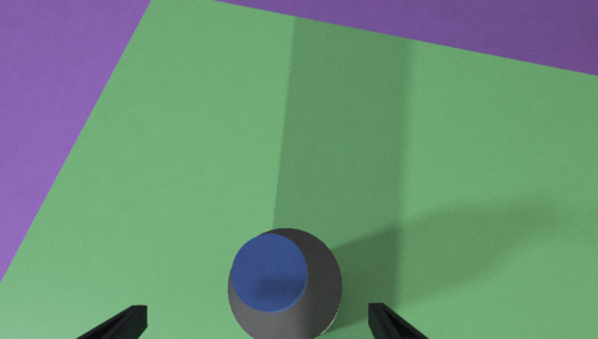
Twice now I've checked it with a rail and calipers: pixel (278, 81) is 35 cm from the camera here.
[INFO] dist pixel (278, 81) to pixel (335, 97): 5 cm.
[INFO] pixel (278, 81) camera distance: 35 cm.
